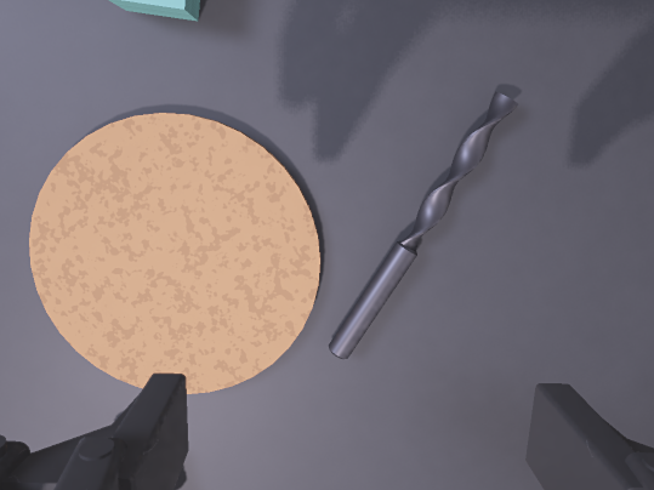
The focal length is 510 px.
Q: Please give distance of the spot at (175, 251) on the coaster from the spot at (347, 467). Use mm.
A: About 101 mm
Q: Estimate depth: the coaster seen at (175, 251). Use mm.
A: About 164 mm
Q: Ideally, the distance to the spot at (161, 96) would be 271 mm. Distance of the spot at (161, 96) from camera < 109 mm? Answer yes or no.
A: No
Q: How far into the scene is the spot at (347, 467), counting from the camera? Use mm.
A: About 189 mm
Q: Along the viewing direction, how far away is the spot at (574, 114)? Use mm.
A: About 161 mm
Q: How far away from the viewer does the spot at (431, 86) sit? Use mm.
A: About 158 mm
